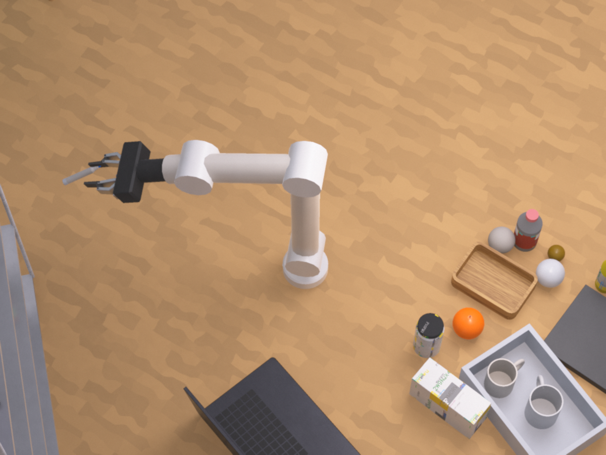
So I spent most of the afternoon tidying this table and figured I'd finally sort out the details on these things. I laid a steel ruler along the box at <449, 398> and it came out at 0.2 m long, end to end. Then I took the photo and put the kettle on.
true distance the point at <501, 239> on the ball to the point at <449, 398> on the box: 0.5 m.
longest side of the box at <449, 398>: 0.2 m.
